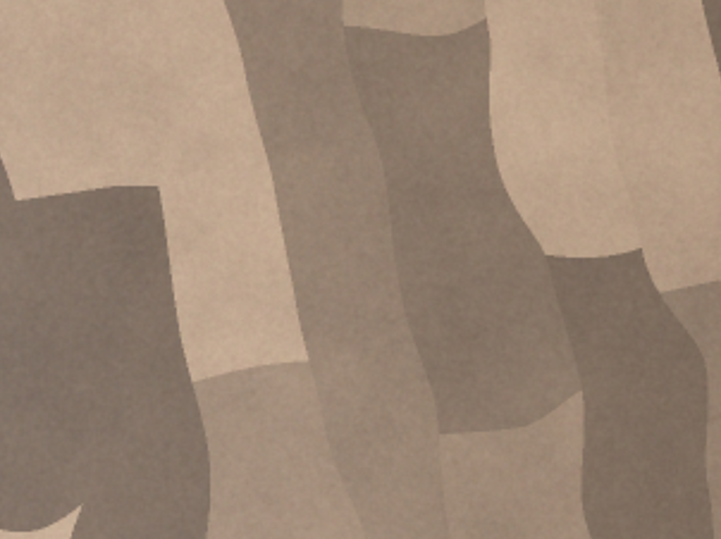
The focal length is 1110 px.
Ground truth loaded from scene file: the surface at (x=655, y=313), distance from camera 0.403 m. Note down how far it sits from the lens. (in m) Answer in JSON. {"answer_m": 0.403}
